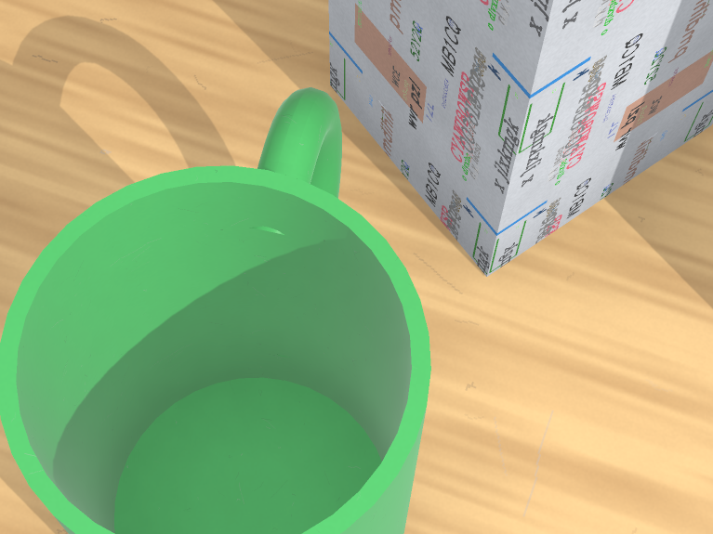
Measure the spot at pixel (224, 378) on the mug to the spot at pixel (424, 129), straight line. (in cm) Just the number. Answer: 7.2
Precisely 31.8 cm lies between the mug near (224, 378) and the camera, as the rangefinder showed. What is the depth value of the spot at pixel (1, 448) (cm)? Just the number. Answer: 31.7
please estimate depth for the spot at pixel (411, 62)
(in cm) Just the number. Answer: 29.7
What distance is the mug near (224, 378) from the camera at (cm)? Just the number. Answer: 31.8
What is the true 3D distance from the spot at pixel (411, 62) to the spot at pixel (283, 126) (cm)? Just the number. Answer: 5.7
